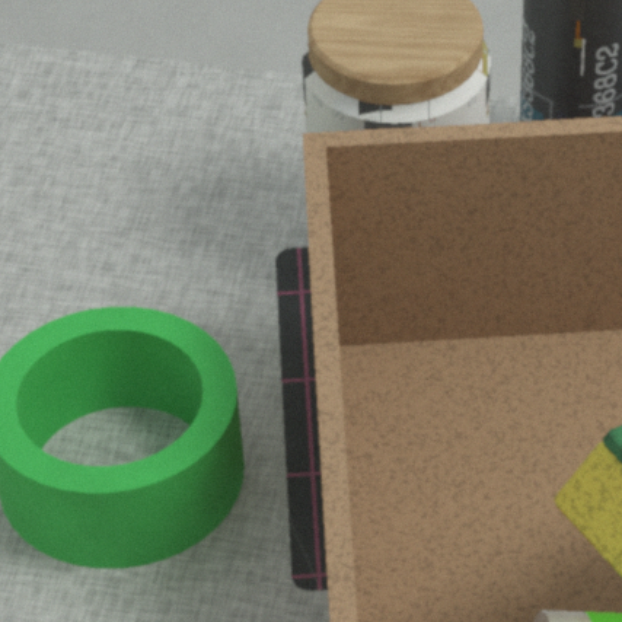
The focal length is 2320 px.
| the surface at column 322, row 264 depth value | 897 mm |
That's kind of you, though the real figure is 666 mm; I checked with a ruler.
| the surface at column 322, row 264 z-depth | 666 mm |
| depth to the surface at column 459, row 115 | 727 mm |
